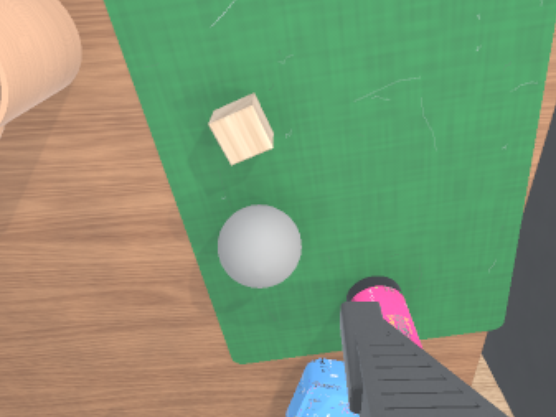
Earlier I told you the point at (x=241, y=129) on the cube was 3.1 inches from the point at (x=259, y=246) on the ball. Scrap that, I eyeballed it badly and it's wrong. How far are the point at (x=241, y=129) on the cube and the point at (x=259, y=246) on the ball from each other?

3.3 inches

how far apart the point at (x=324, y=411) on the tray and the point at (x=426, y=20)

17.1 inches

